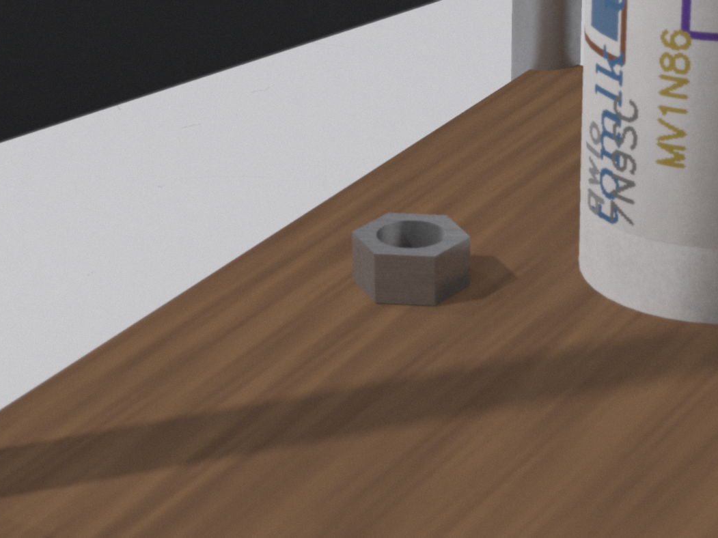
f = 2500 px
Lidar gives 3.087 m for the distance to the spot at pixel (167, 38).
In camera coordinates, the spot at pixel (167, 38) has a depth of 3.087 m.
